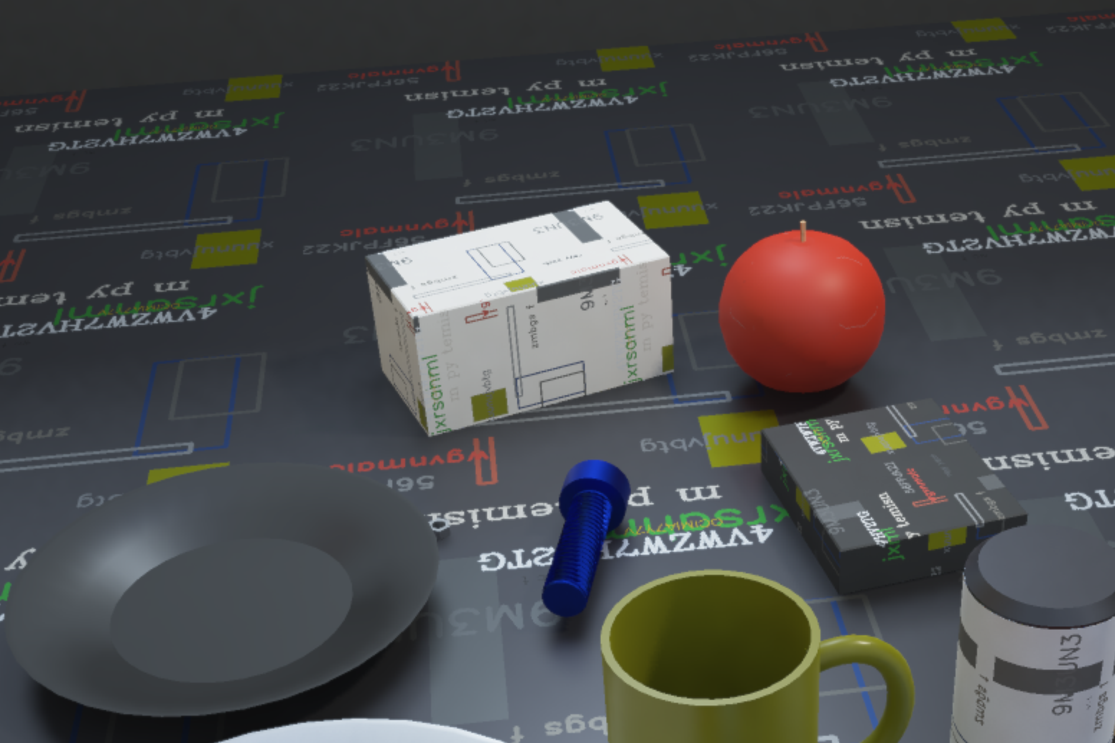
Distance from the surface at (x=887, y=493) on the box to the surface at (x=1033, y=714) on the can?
24.5 cm
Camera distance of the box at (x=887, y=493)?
77.6 cm
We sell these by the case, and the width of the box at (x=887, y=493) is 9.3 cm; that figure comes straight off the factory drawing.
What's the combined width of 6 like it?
55.8 cm
